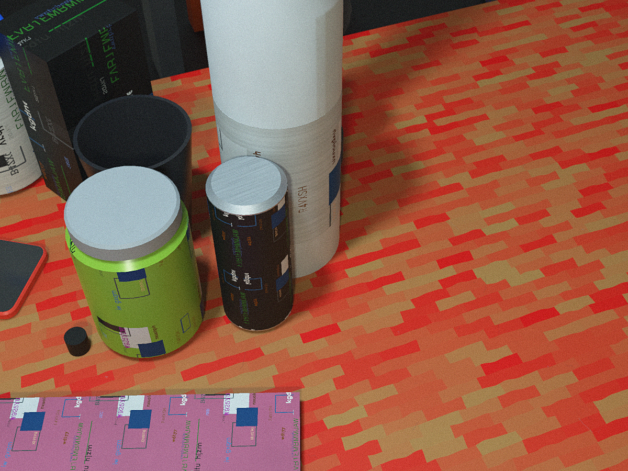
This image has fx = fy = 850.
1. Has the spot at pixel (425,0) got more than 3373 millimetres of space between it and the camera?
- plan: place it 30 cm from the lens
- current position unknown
no
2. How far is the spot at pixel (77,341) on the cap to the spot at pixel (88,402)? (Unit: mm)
51 millimetres
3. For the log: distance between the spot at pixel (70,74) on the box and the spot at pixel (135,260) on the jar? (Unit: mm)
158 millimetres
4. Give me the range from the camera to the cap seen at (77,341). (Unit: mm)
607 millimetres
